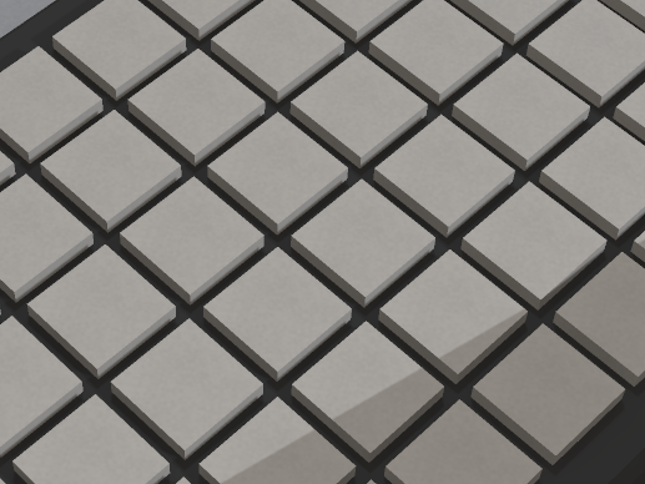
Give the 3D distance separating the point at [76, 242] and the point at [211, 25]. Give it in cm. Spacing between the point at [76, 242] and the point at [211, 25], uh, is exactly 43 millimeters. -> 4.3 cm
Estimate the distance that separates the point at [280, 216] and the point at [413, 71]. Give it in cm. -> 3.2 cm
